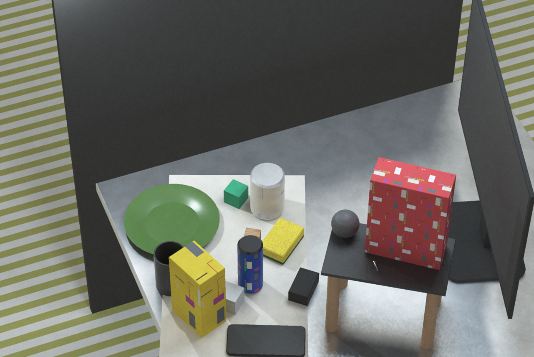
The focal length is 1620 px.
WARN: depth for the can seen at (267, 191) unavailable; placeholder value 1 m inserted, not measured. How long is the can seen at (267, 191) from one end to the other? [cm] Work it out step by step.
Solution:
Distance ~ 348.6 cm
Edge pixels: (267, 162), (267, 219)
Apparent size = 219 - 162 = 57 px
Real size = distance * apparent size / focal length = 348.6 * 57 / 1620 = 12.3 cm
